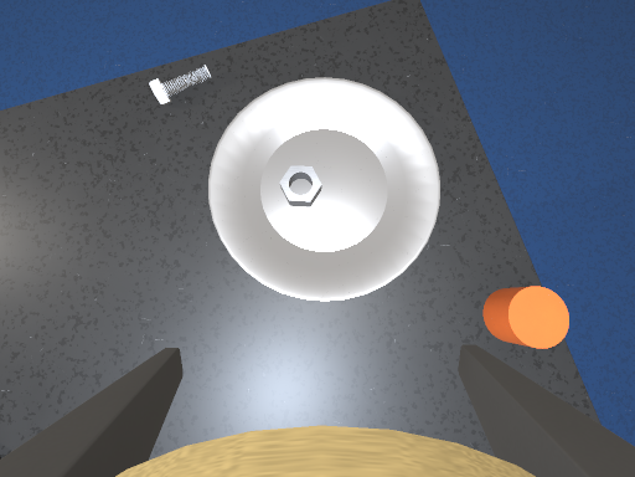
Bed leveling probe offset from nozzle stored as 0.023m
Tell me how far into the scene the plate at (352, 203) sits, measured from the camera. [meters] approximately 0.399m
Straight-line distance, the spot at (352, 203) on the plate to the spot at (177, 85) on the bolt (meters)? approximately 0.236m
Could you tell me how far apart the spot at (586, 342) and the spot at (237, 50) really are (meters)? approximately 1.276m
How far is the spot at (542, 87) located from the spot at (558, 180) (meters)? approximately 0.339m
